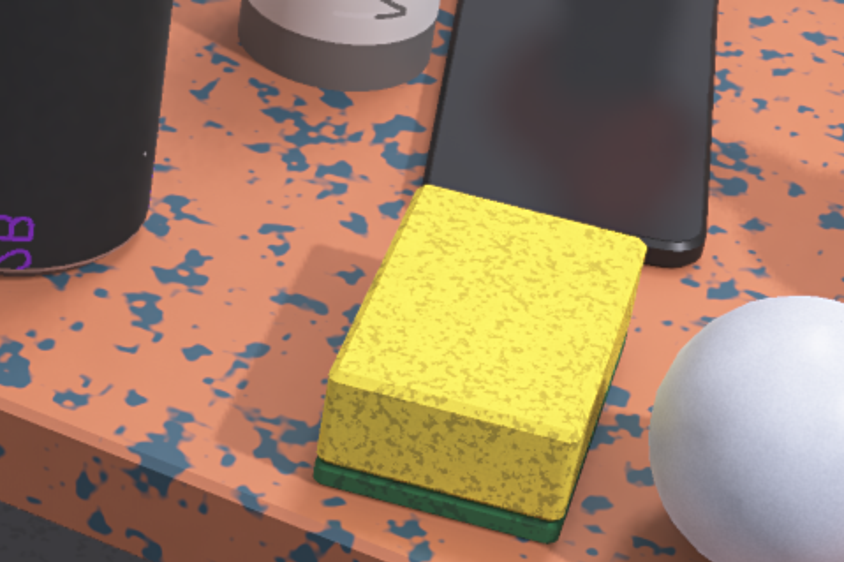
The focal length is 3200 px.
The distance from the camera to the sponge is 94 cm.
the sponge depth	94 cm
